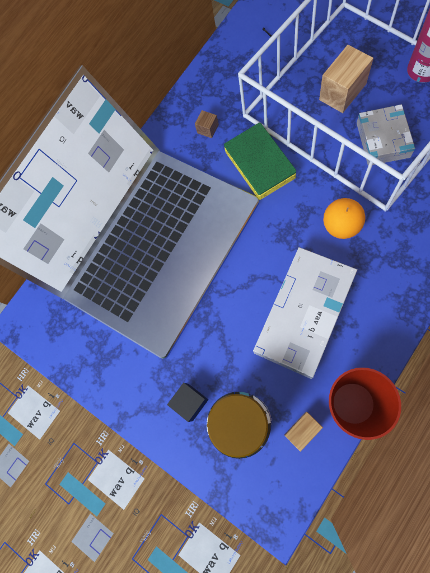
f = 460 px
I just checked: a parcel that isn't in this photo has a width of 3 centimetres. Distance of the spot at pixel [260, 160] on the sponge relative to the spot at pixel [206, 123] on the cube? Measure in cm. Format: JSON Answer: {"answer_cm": 11.6}
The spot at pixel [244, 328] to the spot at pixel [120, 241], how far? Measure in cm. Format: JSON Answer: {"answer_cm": 25.4}
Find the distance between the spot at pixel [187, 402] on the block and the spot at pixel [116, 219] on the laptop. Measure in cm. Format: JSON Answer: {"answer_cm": 33.3}
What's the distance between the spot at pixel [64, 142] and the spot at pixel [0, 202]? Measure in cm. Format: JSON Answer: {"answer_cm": 12.9}
